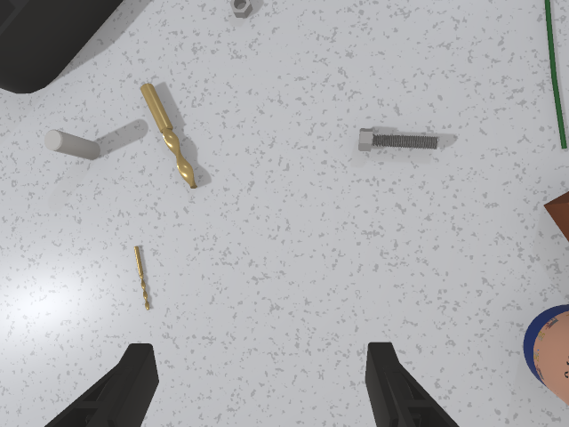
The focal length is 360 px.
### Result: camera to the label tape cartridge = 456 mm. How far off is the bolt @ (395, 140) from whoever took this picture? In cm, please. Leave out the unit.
27.2

